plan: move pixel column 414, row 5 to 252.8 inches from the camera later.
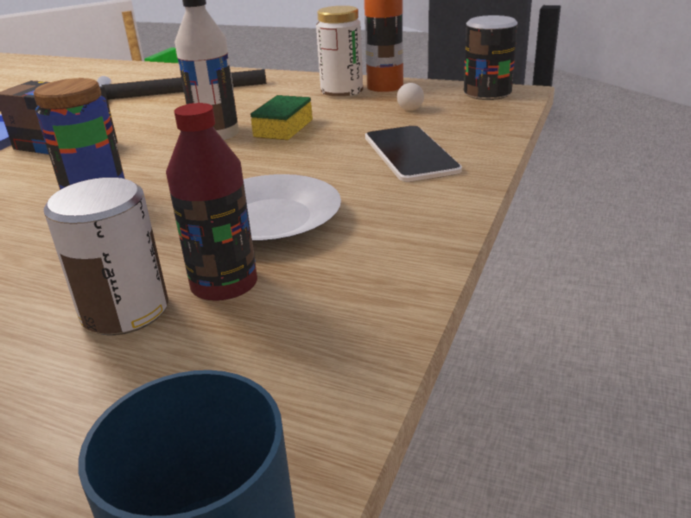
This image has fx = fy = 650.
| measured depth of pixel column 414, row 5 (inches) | 199 |
